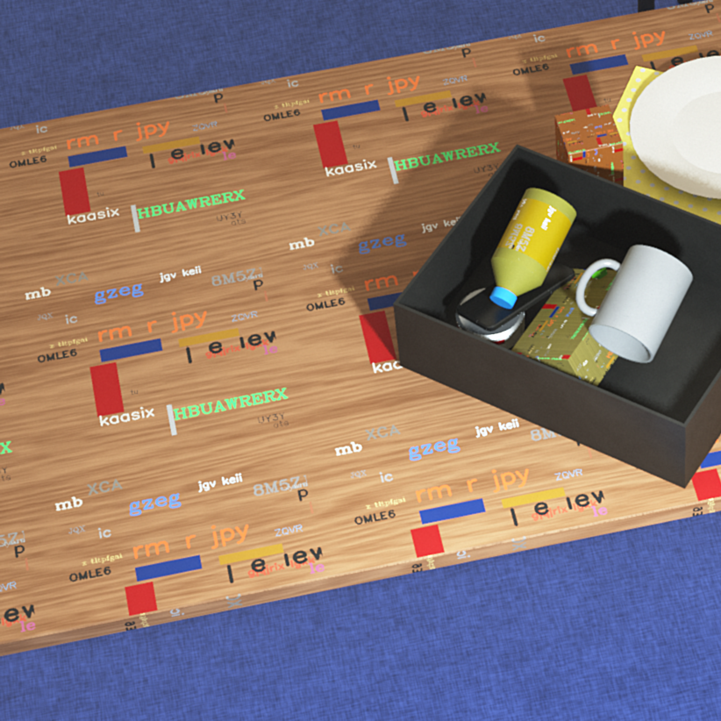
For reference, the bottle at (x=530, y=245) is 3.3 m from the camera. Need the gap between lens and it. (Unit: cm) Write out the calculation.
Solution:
Depth ≈ 330.0 cm (from the question)
Answer: 330.0 cm
